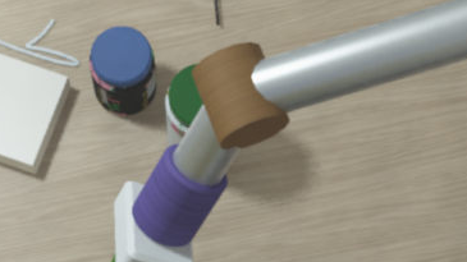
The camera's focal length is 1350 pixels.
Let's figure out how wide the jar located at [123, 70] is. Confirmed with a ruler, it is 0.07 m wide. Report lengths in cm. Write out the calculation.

Actual size ≈ 7.0 cm (from the question)
No estimate is needed, so the answer is 7.0 cm.
